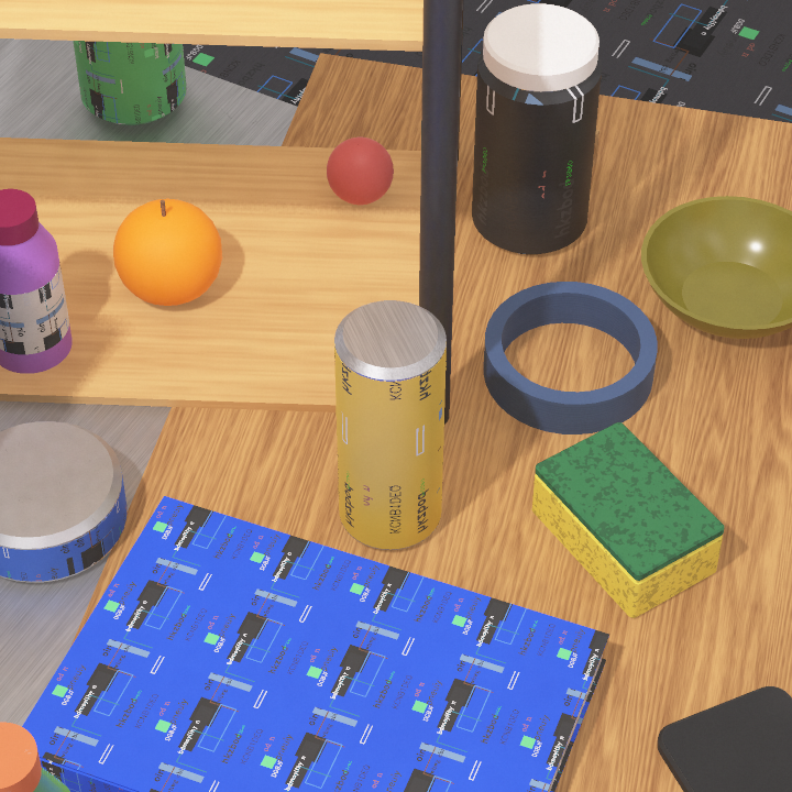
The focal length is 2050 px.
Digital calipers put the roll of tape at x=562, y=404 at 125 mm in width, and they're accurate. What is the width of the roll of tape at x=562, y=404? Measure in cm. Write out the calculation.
Real size = 12.5 cm (from the question)
Answer: 12.5 cm
